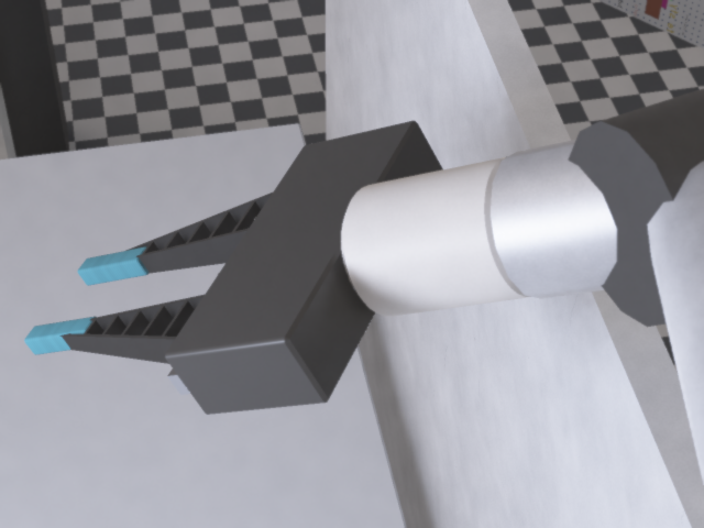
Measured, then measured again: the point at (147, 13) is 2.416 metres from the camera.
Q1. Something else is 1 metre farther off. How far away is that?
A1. That would be 3.416 metres.

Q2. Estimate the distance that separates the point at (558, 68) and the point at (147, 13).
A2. I get 0.69 metres.

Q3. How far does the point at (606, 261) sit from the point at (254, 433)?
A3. I get 0.625 metres.

